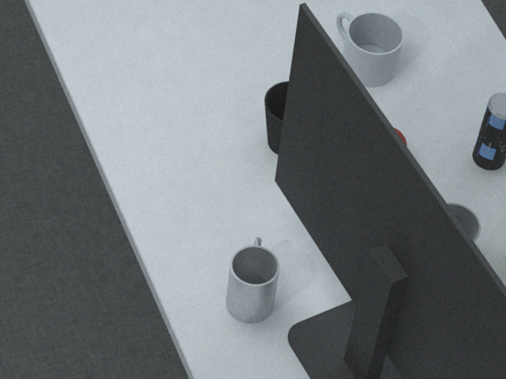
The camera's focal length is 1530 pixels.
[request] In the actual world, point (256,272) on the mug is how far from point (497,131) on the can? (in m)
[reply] 0.43 m.
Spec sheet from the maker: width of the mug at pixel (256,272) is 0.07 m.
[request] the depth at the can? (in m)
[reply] 2.48 m.
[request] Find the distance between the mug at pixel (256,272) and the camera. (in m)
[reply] 2.32 m.
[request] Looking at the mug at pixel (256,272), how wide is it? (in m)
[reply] 0.07 m.
